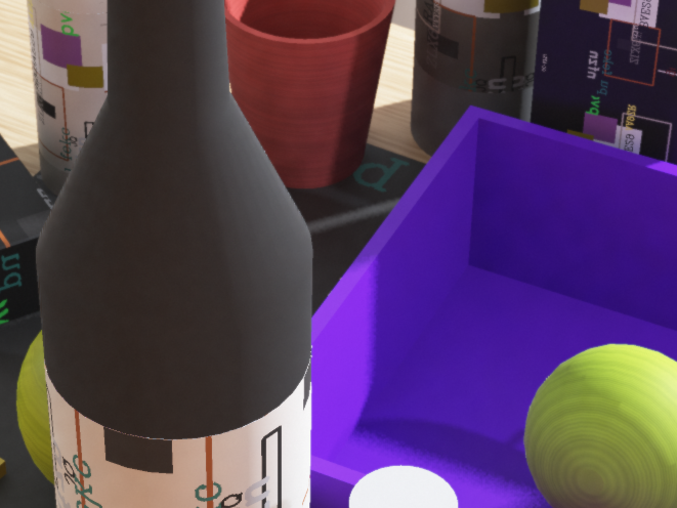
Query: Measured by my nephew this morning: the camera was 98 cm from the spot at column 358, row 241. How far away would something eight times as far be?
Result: 784 cm
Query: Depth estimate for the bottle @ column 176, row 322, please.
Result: 63.9 cm
